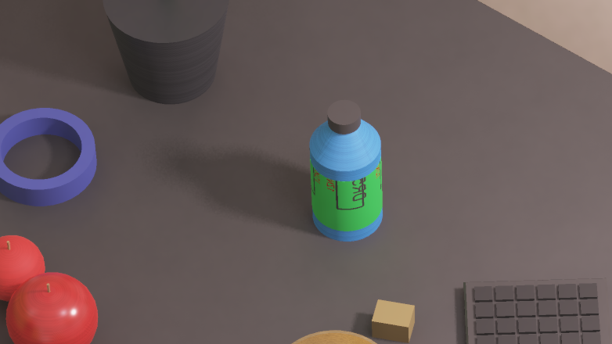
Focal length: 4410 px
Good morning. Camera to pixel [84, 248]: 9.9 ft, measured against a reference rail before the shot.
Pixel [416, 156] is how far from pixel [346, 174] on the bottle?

0.4 ft.

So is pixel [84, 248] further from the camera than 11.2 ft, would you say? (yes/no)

No.

